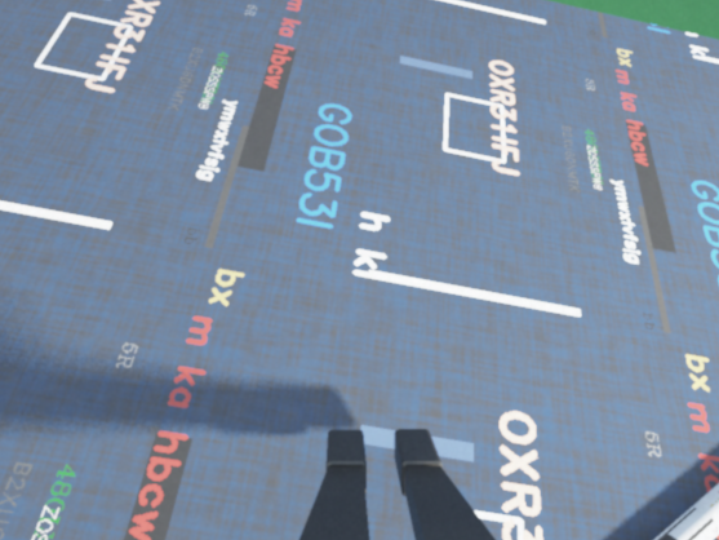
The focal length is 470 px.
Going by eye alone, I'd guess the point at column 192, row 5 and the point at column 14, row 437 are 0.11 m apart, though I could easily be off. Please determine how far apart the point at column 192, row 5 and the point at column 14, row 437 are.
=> 0.191 m
